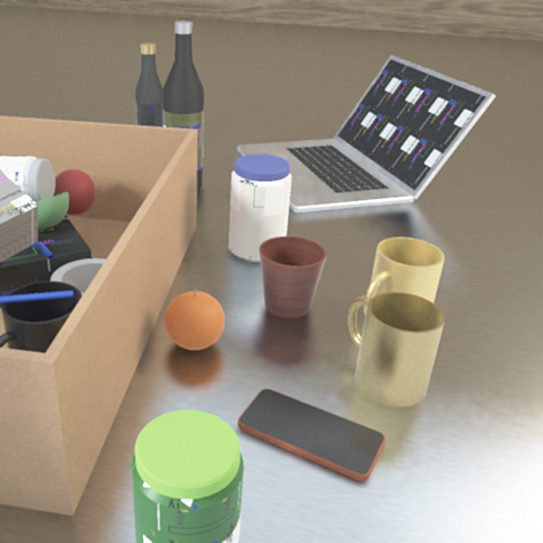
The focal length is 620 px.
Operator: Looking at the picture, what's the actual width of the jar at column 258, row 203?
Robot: ~8.5 cm
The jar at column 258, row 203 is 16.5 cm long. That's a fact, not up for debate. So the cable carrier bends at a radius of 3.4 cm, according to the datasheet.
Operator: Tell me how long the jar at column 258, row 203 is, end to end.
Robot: 16.5 cm
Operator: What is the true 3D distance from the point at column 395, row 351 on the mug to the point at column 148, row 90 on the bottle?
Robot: ~86.9 cm
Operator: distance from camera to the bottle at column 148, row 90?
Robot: ~131.5 cm
